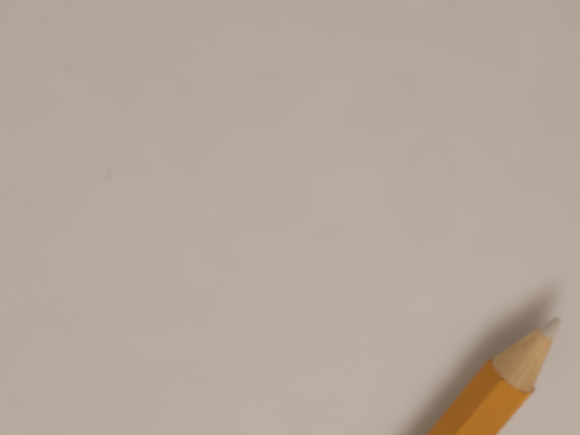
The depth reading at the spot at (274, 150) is 20.8 centimetres.
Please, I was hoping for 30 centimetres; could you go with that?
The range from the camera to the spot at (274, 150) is 20.8 centimetres.
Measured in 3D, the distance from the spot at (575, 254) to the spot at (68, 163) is 9 centimetres.
